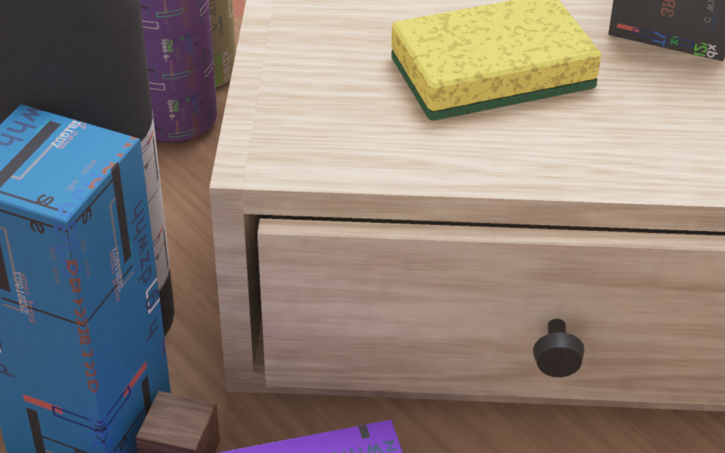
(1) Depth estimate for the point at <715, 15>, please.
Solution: 81.7 cm
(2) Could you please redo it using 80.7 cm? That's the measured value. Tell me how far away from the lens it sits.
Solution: 80.7 cm
